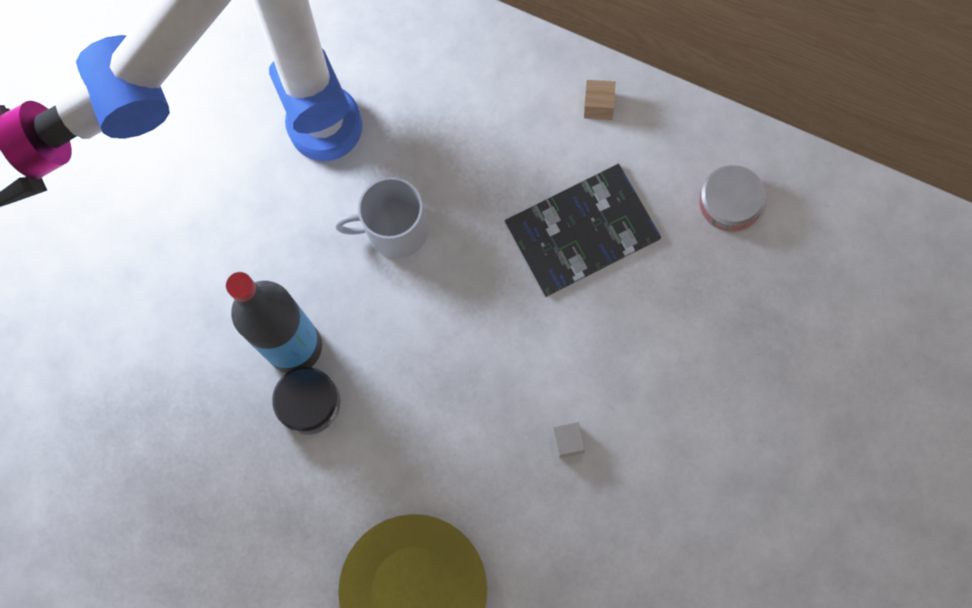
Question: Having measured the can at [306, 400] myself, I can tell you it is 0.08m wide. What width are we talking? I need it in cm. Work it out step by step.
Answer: Physical size = 8.0 cm (as stated)
So the width is 8.0 cm.
